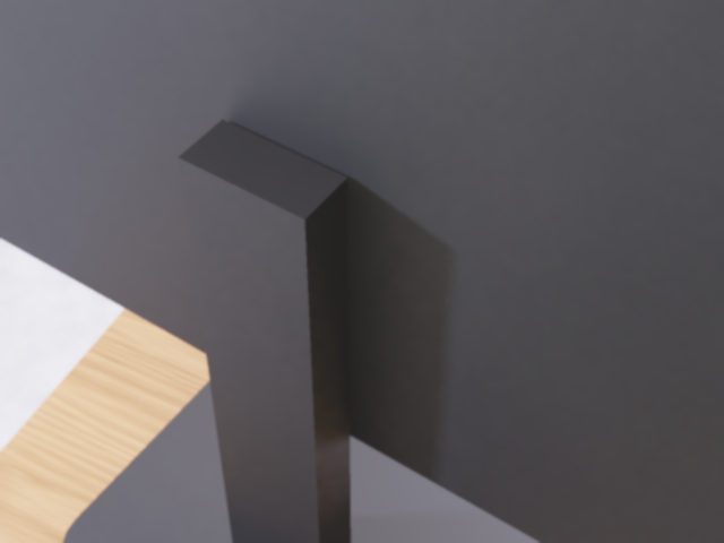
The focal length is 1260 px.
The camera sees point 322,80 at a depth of 0.41 metres.
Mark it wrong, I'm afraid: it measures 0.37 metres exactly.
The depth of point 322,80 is 0.37 metres.
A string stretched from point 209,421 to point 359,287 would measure 0.22 metres.
